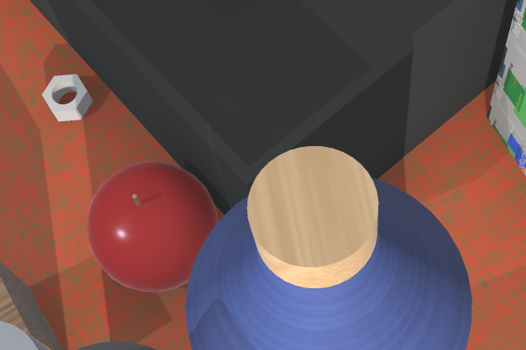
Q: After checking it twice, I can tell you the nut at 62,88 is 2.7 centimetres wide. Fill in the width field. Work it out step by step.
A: Real span = 2.7 cm, as given
No estimate is needed, so the answer is 2.7 cm.
